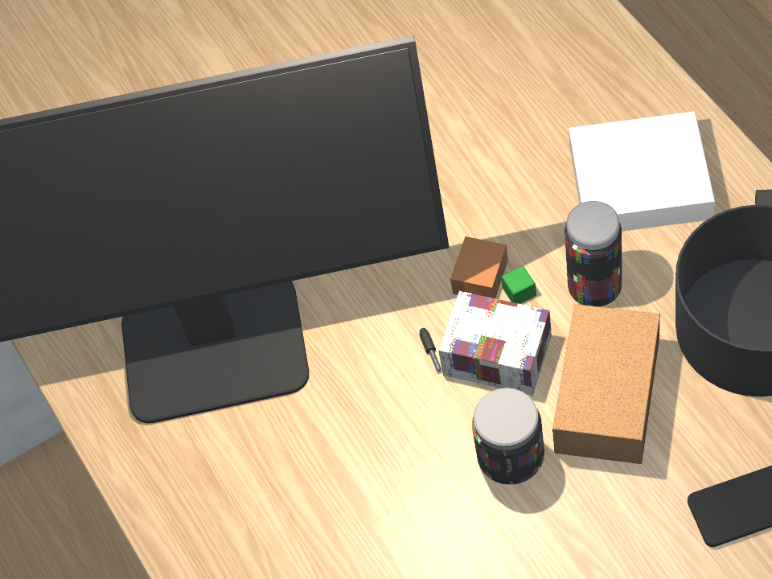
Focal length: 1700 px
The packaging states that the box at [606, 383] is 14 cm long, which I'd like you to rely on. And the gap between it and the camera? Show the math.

Real size = 14.0 cm (from the question)
Opposite edges: (595, 458), (616, 309)
Apparent size = sqrt((616 - 595)**2 + (458 - 309)**2) = 150 px
Distance = focal length * real size / apparent size = 1700 * 14.0 / 150 = 158.7 cm
